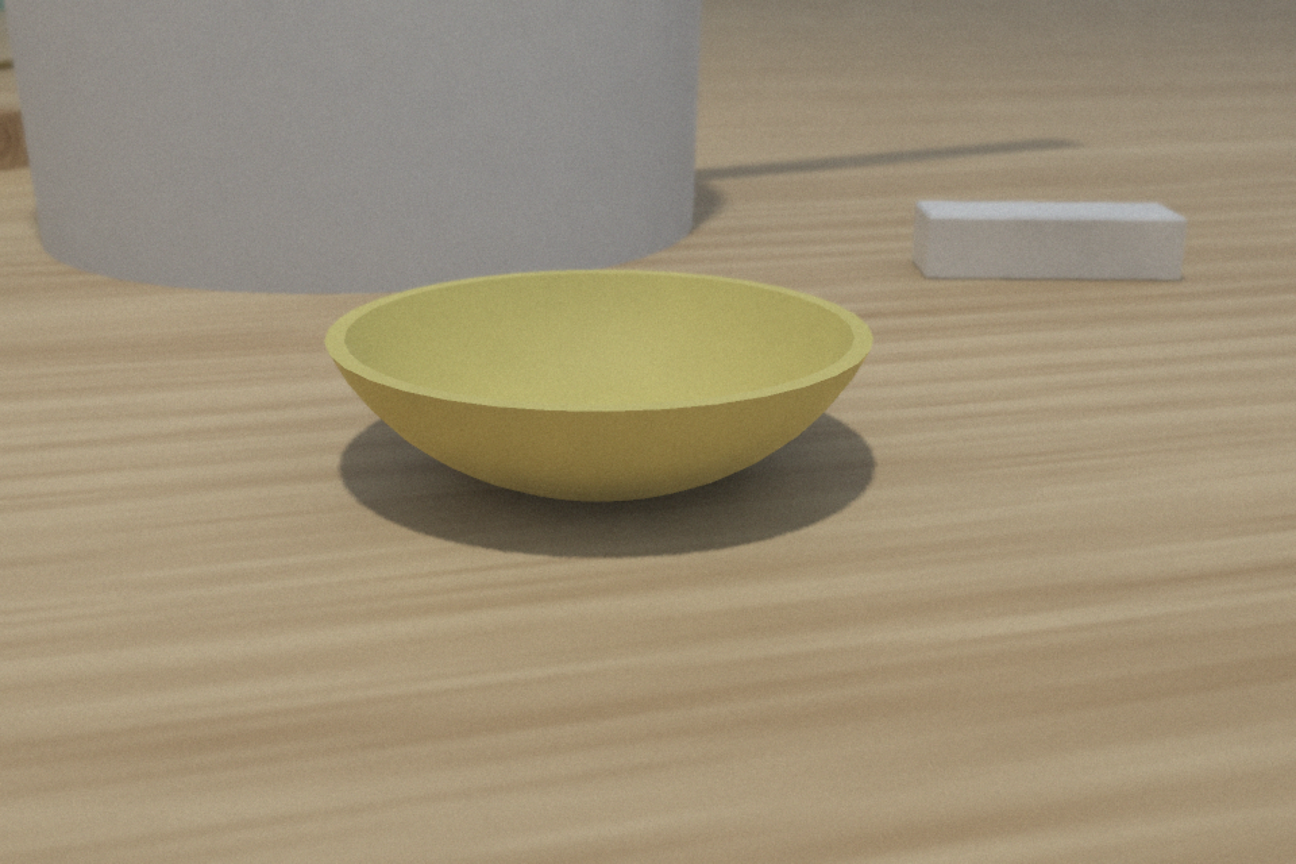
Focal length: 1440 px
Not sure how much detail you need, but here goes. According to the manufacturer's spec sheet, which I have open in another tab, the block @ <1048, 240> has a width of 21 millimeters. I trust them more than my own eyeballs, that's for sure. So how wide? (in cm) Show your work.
Real size ≈ 2.1 cm (as stated)
There's nothing to calculate: the width is 2.1 cm.
